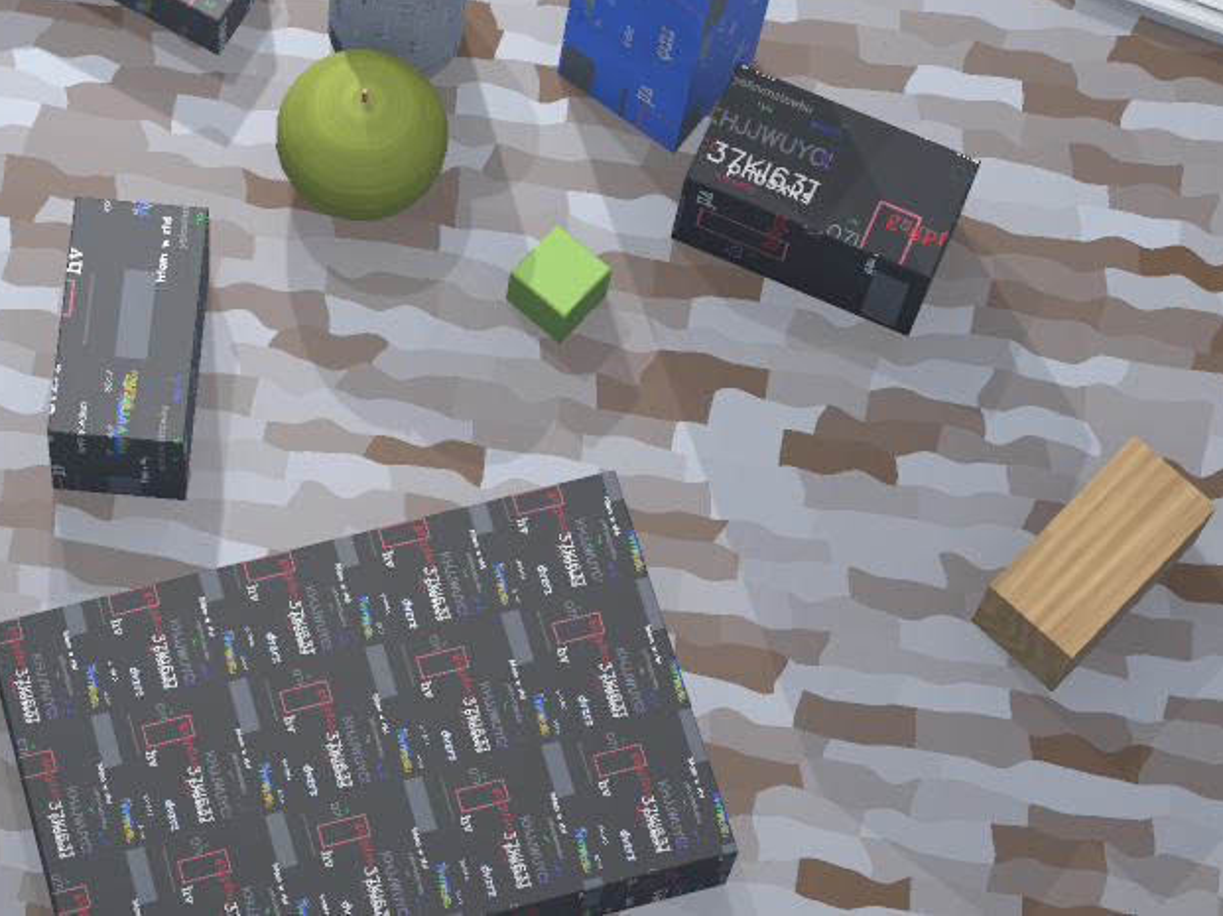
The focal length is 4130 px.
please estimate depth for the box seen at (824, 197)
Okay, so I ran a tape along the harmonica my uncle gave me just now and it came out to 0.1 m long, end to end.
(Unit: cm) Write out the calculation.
Real size: about 12.2 cm
Edges: (700, 147), (943, 248)
Size in the image = sqrt((943 - 700)^2 + (248 - 147)^2) = 263 px
Depth = focal length * real size / size in the image = 4130 * 12.2 / 263 = 191.6 cm
